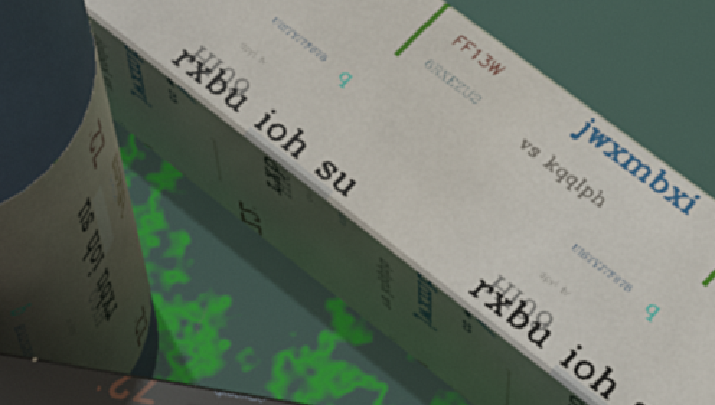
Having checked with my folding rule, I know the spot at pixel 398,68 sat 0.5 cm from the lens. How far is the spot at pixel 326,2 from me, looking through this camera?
45 cm from the camera.
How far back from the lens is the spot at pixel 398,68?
Roughly 44 cm. The 0.5 cm figure must have the wrong number or unit.
